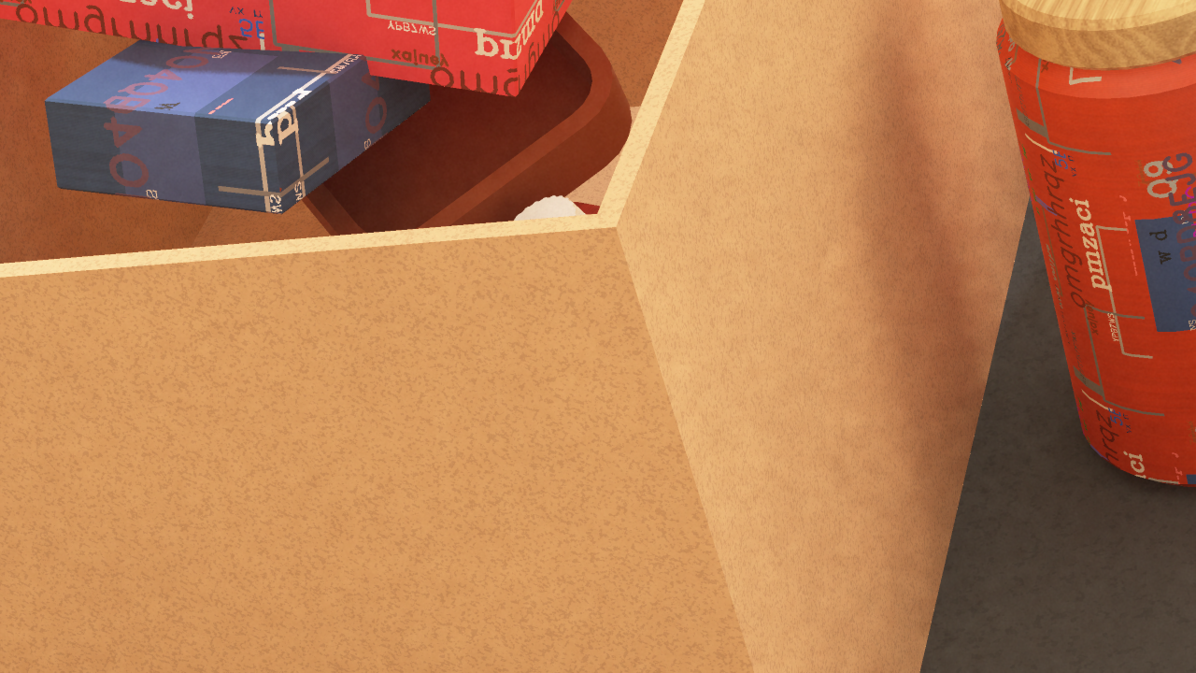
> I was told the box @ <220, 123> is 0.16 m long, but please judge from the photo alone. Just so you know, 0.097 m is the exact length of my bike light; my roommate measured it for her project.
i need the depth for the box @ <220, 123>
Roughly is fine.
Looks like 0.89 m.
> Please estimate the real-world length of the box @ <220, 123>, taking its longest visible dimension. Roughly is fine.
0.1 m or so.
